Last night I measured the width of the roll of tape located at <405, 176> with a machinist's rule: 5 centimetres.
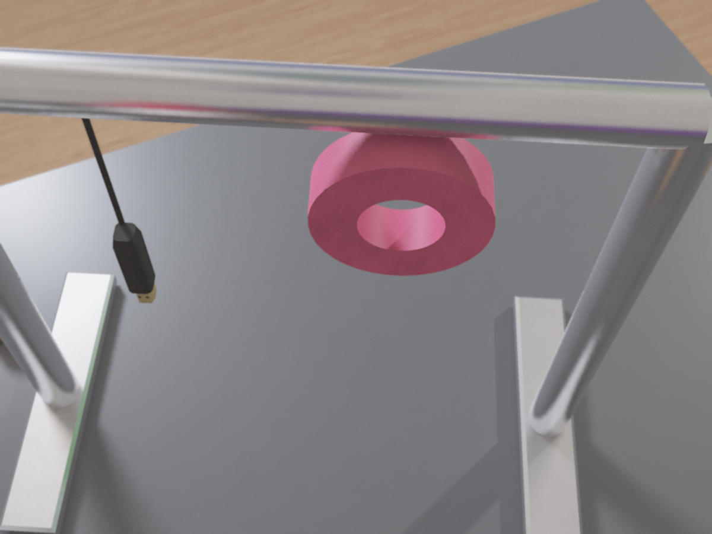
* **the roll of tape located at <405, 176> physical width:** 5 centimetres
